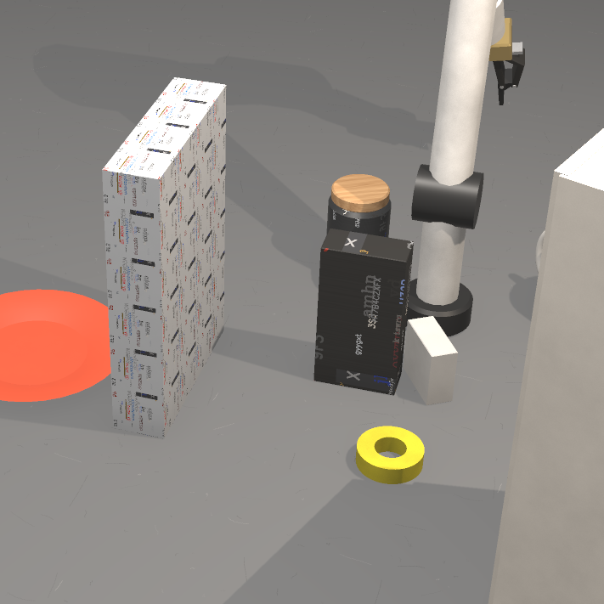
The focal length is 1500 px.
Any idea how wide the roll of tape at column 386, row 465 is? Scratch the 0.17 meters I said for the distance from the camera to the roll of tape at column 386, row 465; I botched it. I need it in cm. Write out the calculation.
Depth ≈ 148.0 cm
Endpoints: (356, 452), (423, 458)
Apparent size = √((423 − 356)² + (458 − 452)²) = 67 px
True size = depth × apparent size ÷ focal length = 148.0 × 67 ÷ 1500 = 6.6 cm
